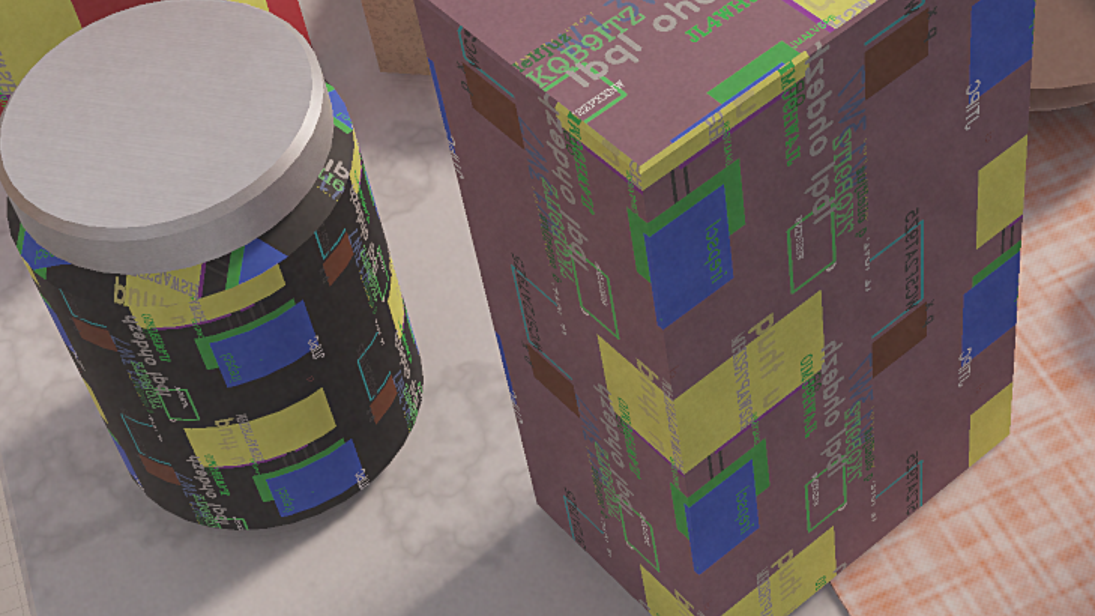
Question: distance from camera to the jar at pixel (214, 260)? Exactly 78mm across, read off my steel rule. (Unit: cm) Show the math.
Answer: Physical size ≈ 7.8 cm (from the question)
Edge pixels: (63, 340), (370, 186)
Apparent size = √((370 − 63)² + (340 − 186)²) = 343 px
Focal length ≈ 2090 px
Depth = focal length × physical size / apparent size = 2090 × 7.8 / 343 = 47.5 cm
